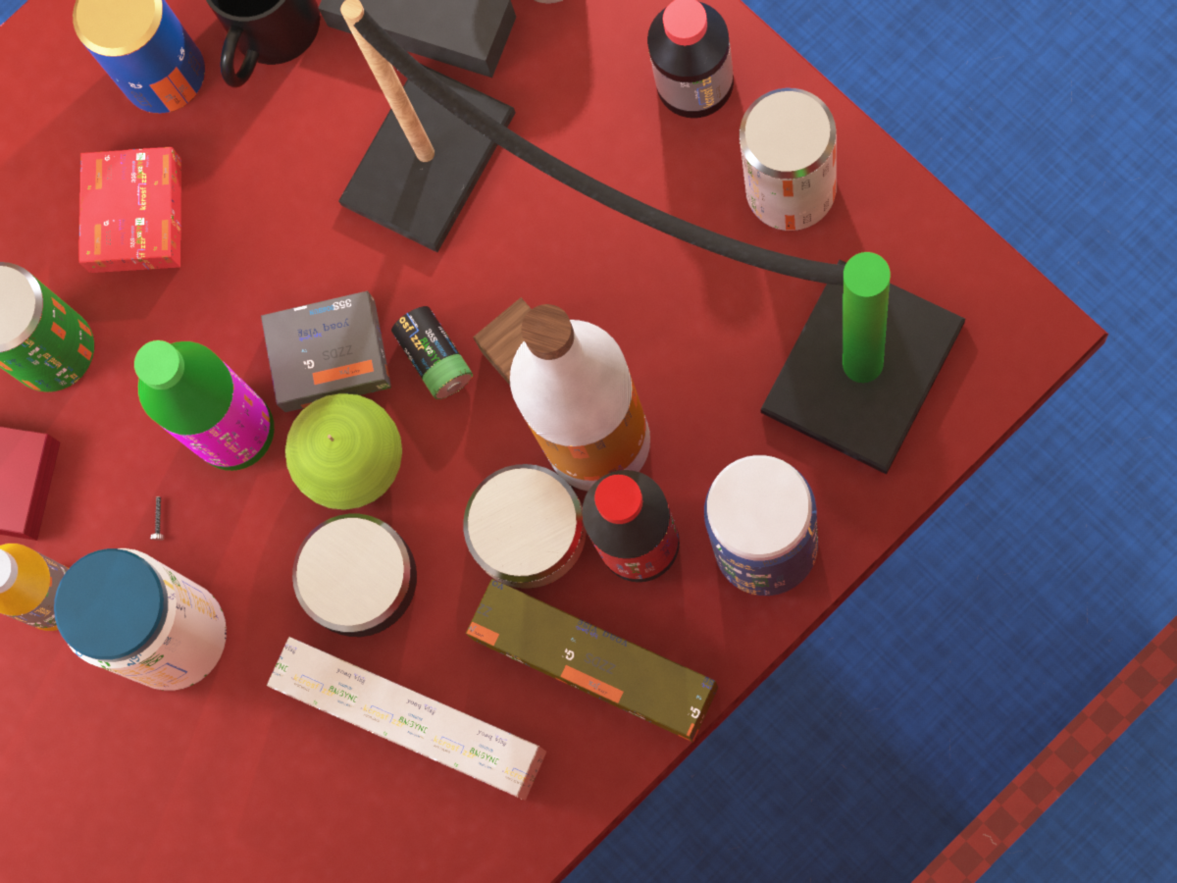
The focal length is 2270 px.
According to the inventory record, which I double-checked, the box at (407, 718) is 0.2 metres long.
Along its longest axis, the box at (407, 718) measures 0.2 metres.
